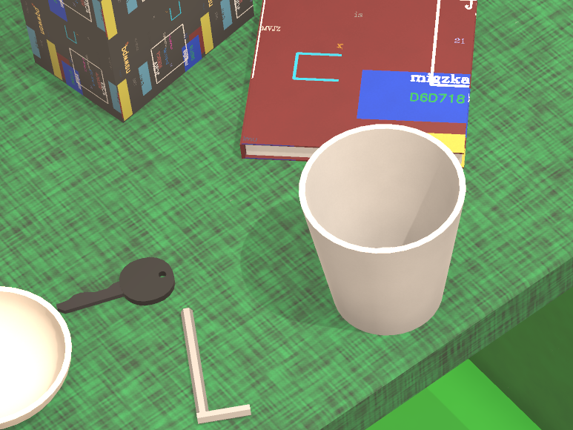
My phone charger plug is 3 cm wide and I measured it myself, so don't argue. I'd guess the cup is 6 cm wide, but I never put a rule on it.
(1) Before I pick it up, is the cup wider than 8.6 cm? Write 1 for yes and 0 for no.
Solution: 0
